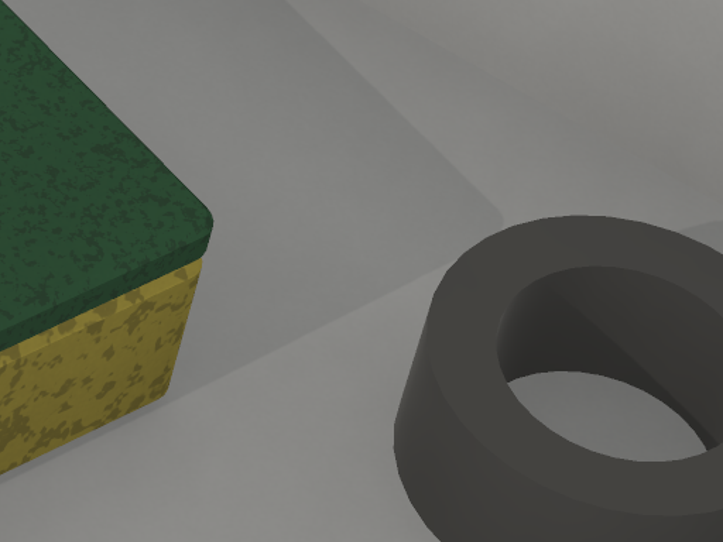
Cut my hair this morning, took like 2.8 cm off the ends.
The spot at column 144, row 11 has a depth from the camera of 92.4 cm.
